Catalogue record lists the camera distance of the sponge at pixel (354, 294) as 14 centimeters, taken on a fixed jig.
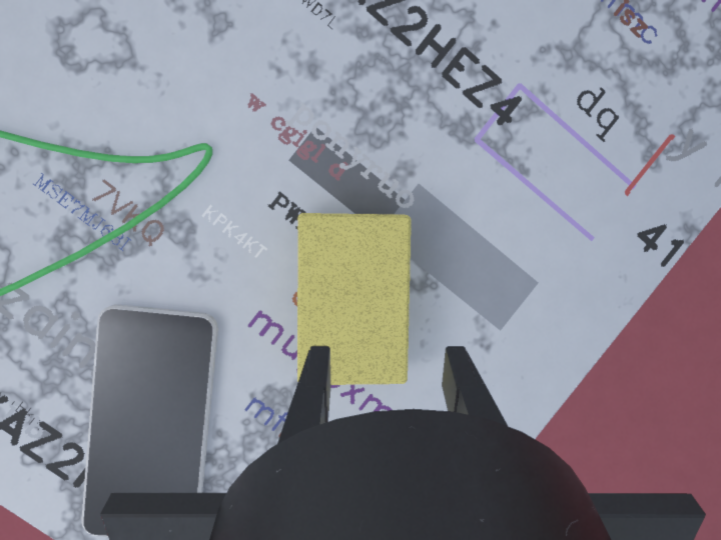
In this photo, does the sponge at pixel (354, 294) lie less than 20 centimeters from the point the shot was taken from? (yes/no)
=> Yes.
